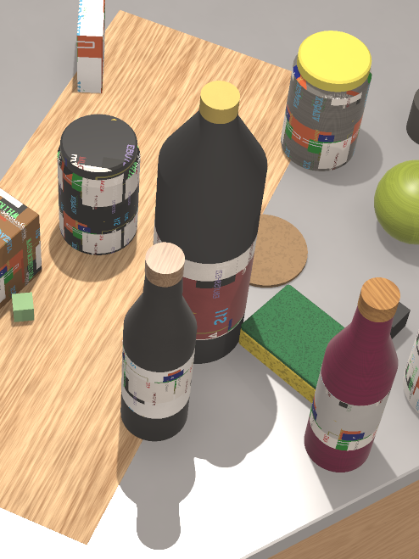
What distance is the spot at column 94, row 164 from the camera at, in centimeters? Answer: roughly 123.6 centimetres
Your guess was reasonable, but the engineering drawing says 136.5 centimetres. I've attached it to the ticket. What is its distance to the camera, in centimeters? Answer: 136.5 centimetres
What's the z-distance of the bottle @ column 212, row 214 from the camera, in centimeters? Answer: roughly 120.7 centimetres
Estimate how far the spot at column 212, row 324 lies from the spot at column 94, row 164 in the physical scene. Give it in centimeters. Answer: roughly 19.6 centimetres
